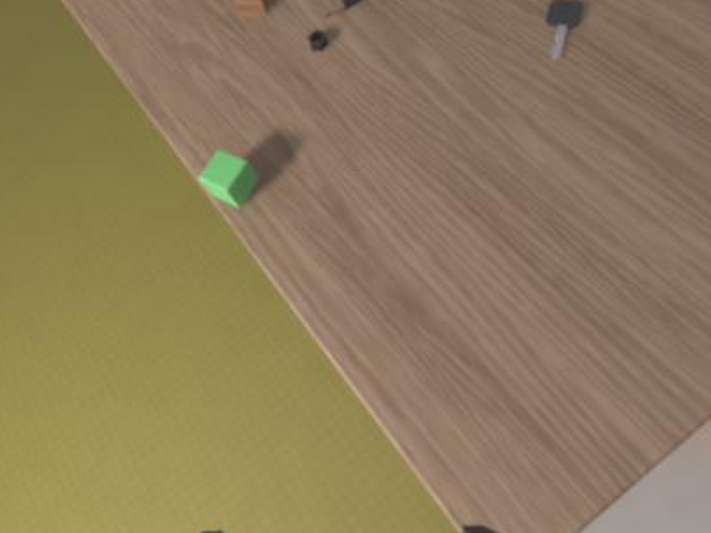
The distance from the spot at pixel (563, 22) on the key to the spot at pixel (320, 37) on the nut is 16.4 cm.
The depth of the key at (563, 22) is 34.3 cm.
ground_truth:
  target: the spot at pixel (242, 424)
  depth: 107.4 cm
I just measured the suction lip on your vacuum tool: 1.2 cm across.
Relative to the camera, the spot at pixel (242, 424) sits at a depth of 107.4 cm.
